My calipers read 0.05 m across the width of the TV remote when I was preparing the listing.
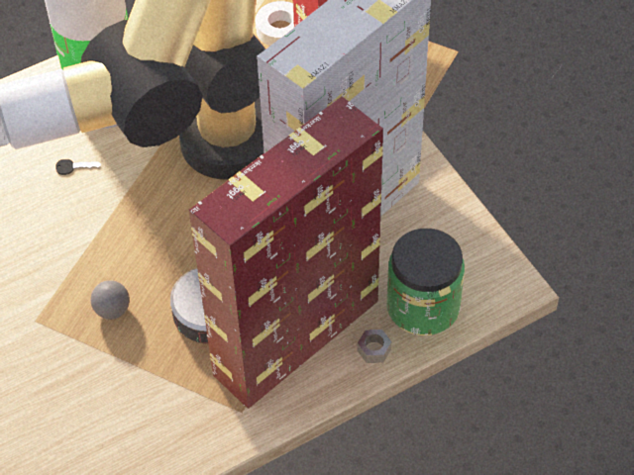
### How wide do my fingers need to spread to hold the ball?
0.04 m

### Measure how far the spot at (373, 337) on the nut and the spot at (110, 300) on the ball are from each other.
0.29 m

